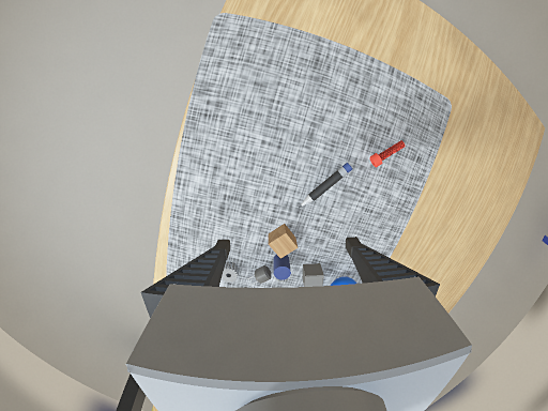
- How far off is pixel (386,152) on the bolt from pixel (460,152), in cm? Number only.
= 16.5
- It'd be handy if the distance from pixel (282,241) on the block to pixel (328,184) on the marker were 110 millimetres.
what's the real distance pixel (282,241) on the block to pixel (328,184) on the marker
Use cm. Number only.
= 10.7
